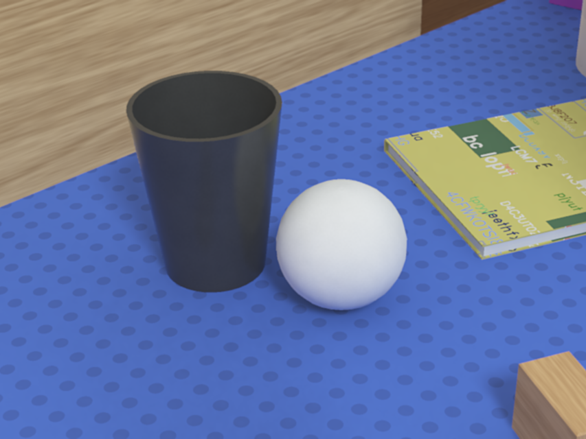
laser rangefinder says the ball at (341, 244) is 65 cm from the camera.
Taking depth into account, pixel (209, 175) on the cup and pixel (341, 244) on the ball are 9 cm apart.
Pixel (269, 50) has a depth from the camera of 136 cm.
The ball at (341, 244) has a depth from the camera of 65 cm.
